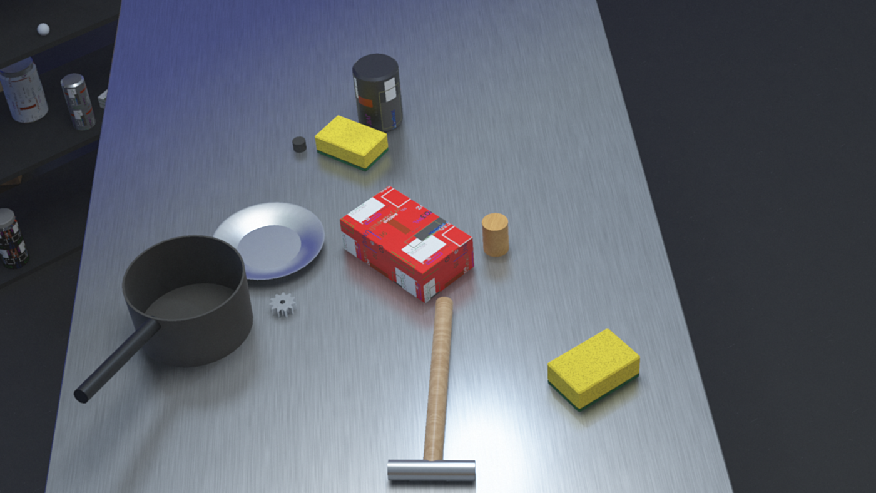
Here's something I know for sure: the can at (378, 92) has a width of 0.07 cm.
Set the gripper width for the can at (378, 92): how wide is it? 0.07 cm can't be right. It looks like about 0.07 metres.
